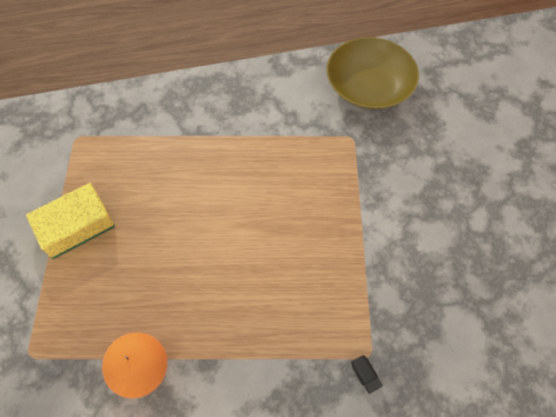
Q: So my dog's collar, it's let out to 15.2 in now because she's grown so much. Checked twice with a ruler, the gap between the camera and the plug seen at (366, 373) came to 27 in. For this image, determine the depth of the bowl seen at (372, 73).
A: 37.2 in
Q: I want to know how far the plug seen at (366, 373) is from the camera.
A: 27 in
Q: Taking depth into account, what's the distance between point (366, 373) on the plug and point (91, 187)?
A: 19 in
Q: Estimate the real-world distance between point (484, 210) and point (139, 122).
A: 23.2 in
